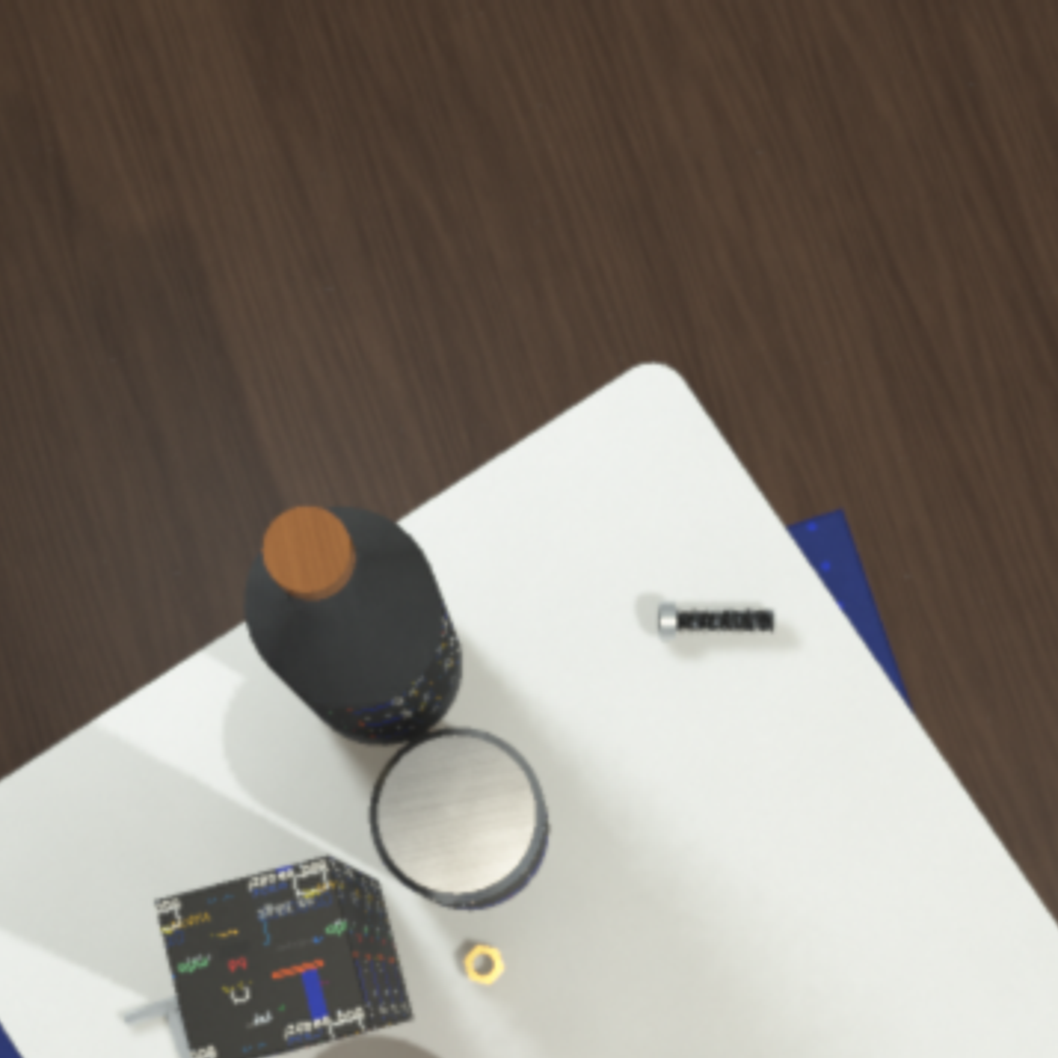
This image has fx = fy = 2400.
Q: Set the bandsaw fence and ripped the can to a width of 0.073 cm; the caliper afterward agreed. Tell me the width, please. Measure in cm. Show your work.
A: 0.073 cm can't be right, so I'll go by the picture.
Depth ≈ 100.5 cm
Edges: (371, 817), (546, 817)
Span in pixels = 546 - 371 = 175 px
True span = depth · span in pixels / focal length = 100.5 · 175 / 2400 = 7.3 cm
